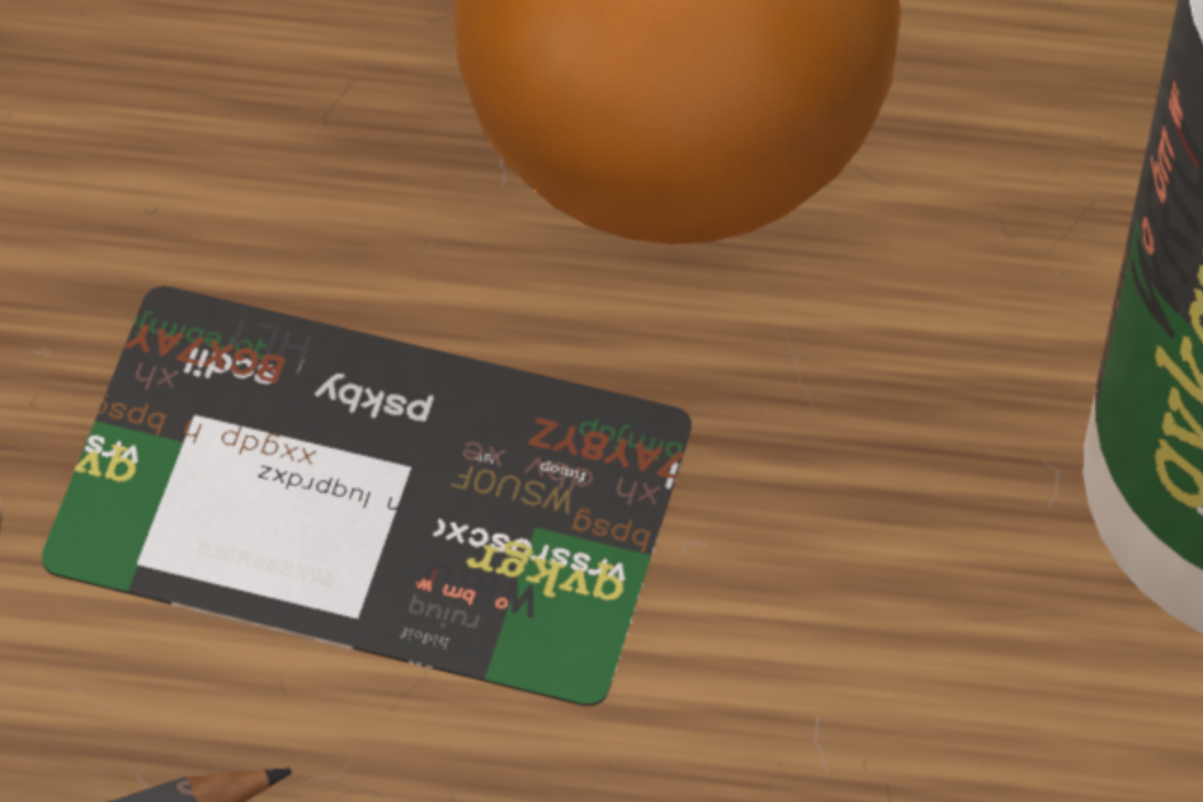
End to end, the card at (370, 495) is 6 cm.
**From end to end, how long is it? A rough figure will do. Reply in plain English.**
6 cm end to end.

